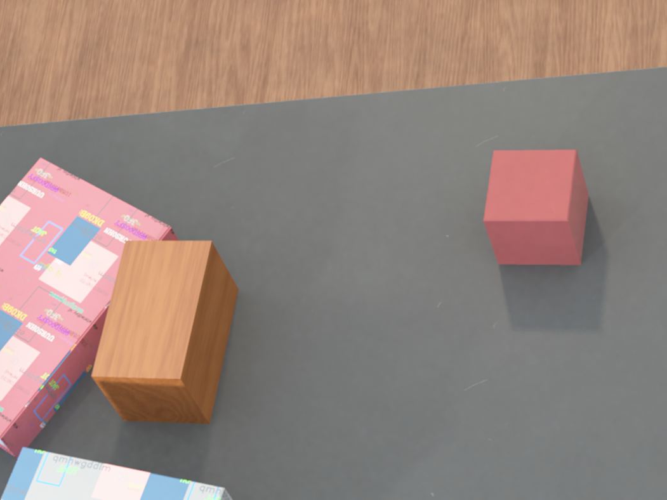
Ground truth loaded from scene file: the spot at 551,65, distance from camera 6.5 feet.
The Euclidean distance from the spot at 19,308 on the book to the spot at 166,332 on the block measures 0.4 feet.
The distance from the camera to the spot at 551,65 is 6.5 feet.
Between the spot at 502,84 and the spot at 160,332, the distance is 0.8 feet.
